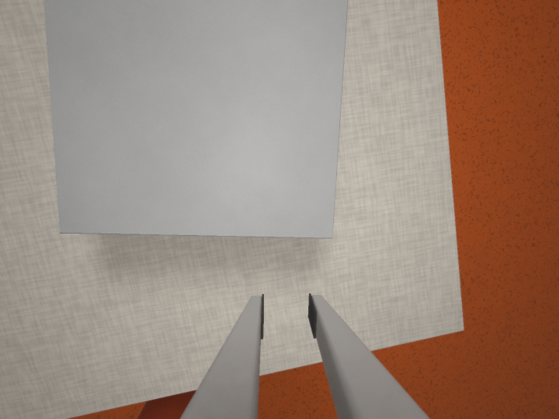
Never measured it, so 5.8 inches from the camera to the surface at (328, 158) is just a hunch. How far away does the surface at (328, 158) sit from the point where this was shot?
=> Depth: 7.1 inches.
